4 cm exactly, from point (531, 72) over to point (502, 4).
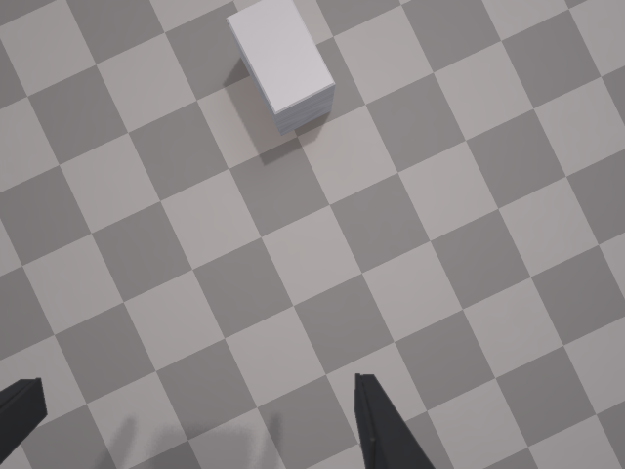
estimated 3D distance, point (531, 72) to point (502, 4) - 4 cm
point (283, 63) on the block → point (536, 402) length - 21.4 cm
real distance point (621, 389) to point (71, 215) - 30.7 cm
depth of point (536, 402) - 20.5 cm
